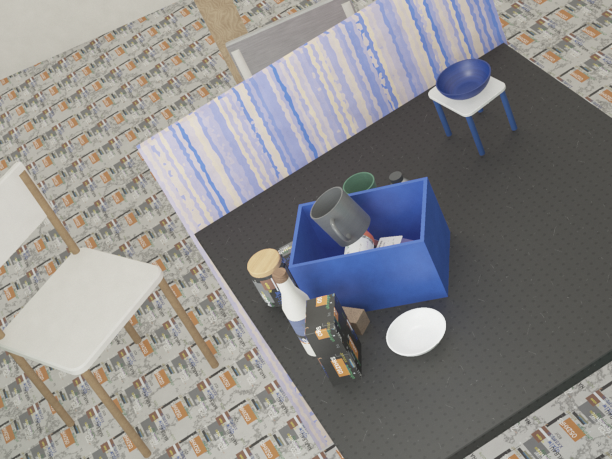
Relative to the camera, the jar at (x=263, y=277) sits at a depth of 2.7 m.
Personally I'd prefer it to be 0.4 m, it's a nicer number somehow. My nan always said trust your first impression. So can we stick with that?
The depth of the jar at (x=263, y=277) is 2.7 m.
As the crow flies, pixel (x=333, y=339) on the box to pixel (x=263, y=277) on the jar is 0.3 m.
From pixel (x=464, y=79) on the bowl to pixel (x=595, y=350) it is 0.8 m.
